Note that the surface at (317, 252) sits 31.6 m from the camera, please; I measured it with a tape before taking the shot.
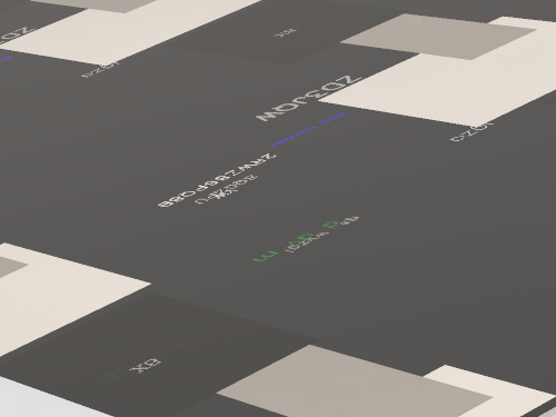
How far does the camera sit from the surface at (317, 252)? 31.6 m can't be right. It looks like about 31.6 centimetres.
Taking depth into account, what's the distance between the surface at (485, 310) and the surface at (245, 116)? 9.5 centimetres
